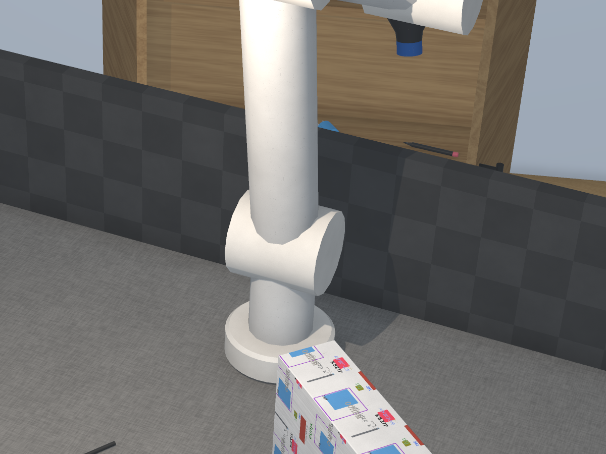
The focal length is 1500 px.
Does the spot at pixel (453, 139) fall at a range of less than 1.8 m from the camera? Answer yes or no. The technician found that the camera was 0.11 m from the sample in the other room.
no
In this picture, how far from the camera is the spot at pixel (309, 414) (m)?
1.32 m
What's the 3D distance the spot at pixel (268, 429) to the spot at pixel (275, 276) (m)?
0.16 m
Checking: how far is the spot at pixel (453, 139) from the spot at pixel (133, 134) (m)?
1.03 m
